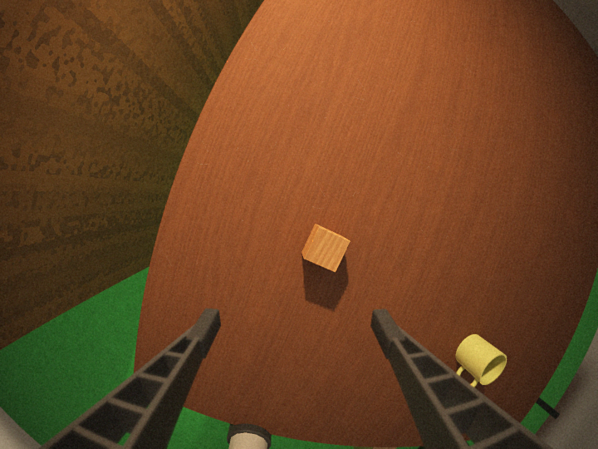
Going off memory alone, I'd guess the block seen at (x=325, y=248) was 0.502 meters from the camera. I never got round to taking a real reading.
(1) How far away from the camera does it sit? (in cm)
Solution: ~32.3 centimeters.
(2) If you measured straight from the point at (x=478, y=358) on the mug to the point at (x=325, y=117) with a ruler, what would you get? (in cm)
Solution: ~48.7 centimeters.
